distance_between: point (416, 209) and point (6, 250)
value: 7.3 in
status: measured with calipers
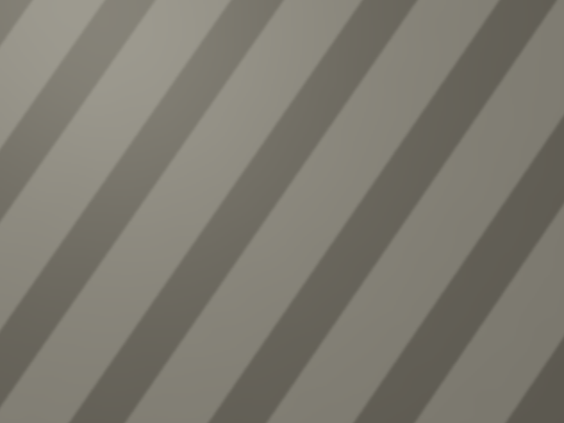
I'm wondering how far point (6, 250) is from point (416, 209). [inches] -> 7.3 in.
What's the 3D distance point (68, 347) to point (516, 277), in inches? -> 7.7 in.
